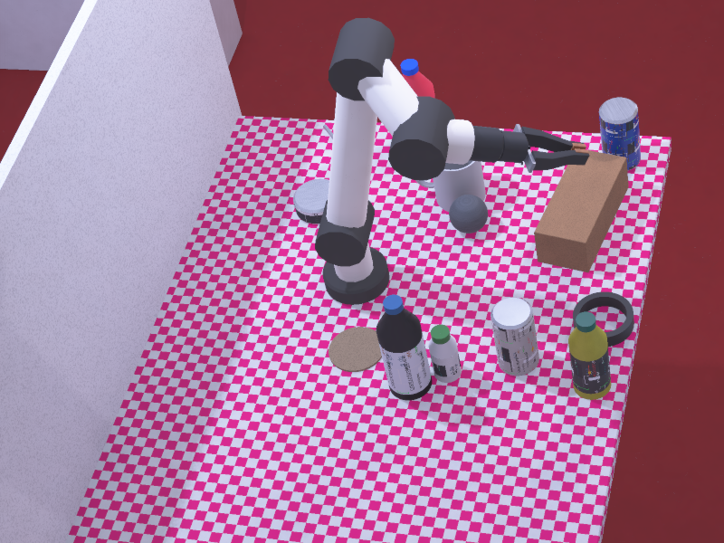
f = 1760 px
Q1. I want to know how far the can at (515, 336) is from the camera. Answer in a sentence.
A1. It's roughly 2.72 m from the lens.

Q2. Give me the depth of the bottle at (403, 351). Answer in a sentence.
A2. That's 2.71 m.

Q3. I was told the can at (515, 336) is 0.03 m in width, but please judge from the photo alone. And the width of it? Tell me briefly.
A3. 0.06 m

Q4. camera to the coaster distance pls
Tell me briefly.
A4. Estimated at 2.88 m.

